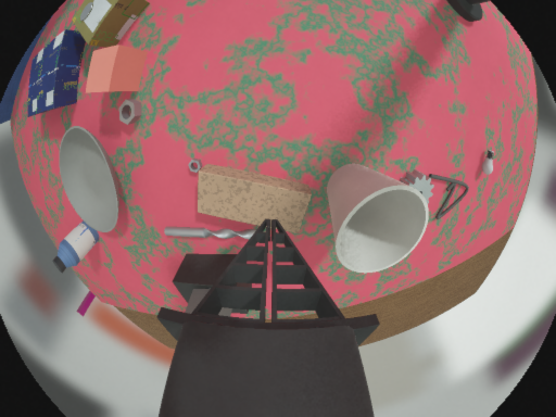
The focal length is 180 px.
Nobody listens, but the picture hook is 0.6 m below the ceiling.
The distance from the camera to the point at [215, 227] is 0.22 m.
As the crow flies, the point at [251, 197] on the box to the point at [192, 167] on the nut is 0.07 m.
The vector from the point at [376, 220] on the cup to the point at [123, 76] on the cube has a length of 0.3 m.
